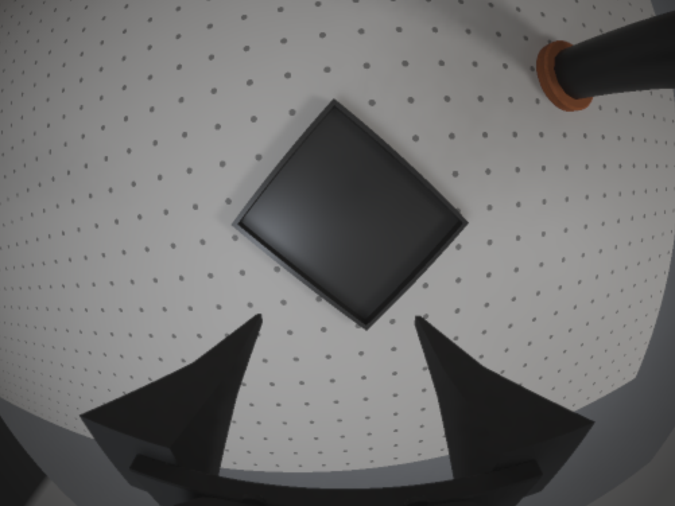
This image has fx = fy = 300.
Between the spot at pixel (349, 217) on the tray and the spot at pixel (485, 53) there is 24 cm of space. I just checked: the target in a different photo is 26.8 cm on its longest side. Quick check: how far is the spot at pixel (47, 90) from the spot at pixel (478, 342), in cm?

70

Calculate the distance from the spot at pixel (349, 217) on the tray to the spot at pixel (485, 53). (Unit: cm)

24

